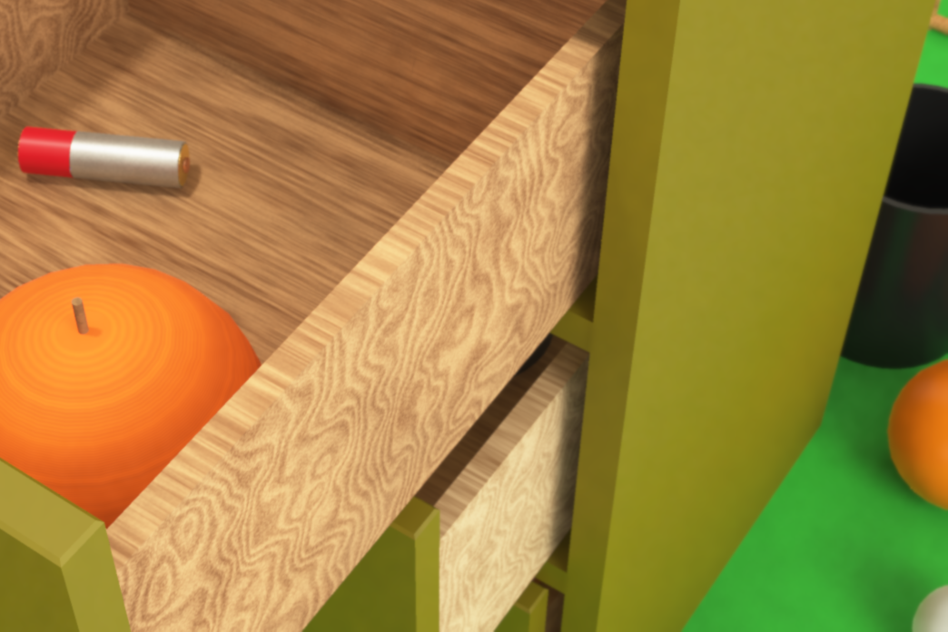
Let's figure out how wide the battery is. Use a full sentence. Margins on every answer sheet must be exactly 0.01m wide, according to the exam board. Measured across, the battery comes to 0.014m.
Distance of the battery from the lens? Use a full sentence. The range from the camera to the battery is 0.54m.
